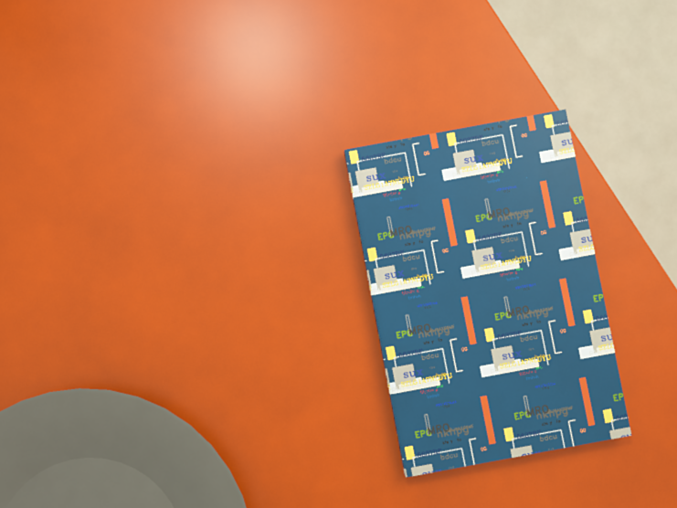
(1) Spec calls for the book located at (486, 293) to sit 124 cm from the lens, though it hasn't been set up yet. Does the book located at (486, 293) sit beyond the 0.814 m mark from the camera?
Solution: No
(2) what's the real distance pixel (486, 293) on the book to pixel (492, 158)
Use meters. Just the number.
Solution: 0.098
